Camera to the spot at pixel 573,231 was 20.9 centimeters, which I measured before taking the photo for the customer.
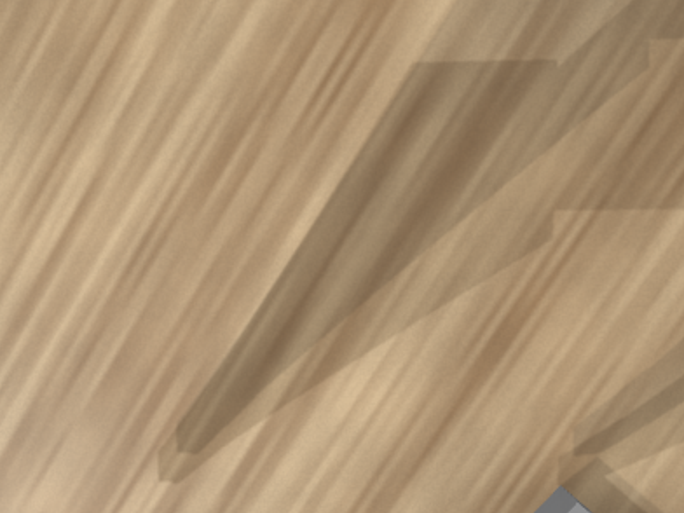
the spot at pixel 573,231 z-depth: 20.9 centimeters.
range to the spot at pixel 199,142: 20.4 centimeters.
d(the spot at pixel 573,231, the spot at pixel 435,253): 4.8 centimeters.
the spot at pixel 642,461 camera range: 21.2 centimeters.
